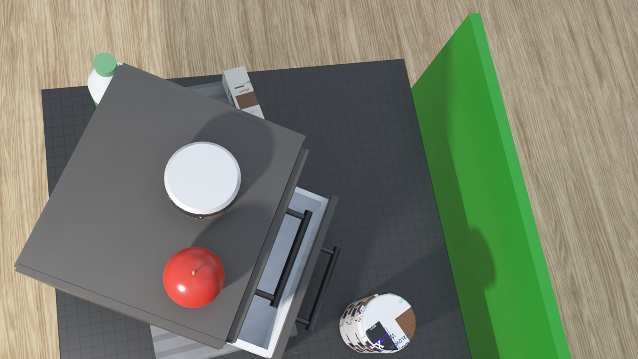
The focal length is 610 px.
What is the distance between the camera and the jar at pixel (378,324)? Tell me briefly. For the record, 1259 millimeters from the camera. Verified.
The camera is 1259 millimeters from the jar at pixel (378,324).
